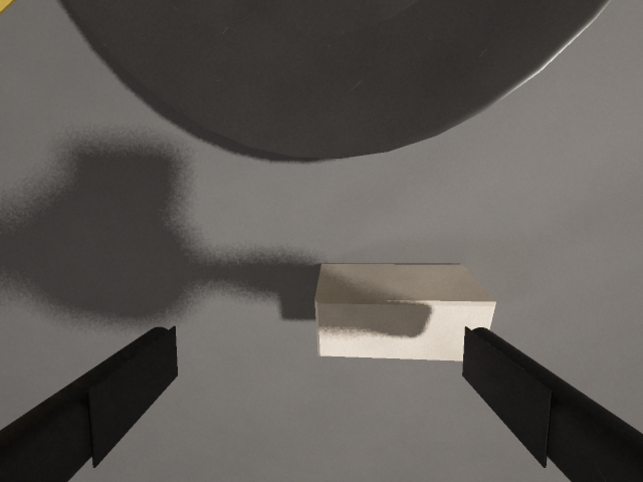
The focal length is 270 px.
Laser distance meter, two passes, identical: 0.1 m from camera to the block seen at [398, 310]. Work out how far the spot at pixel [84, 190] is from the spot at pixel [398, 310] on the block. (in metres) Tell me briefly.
It comes to 0.153 m.
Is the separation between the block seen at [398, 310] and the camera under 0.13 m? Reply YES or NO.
YES
